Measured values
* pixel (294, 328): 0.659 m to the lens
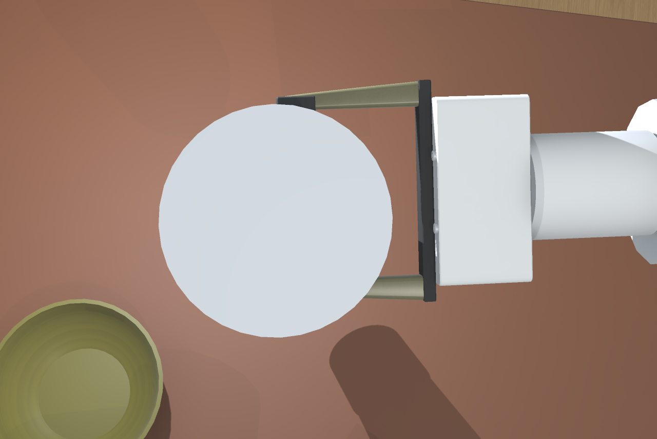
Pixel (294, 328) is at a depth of 0.659 m.
